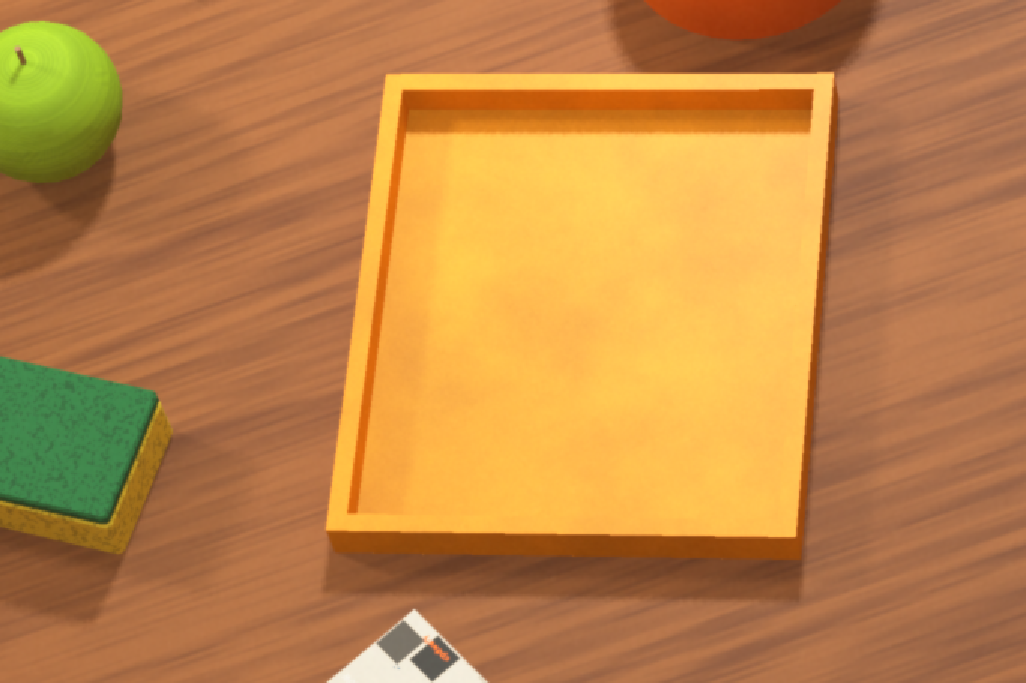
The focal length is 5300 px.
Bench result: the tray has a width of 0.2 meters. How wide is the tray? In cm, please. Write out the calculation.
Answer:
Real span: about 20.0 cm (your figure)
So the width is 20.0 cm.
